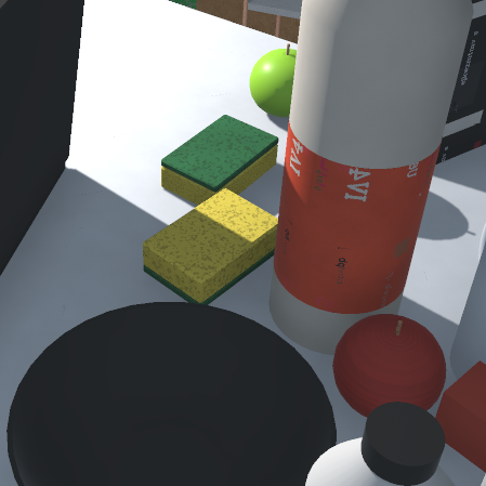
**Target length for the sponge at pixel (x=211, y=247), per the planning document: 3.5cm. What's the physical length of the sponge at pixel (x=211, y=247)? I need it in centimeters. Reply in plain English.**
9.3cm end to end.

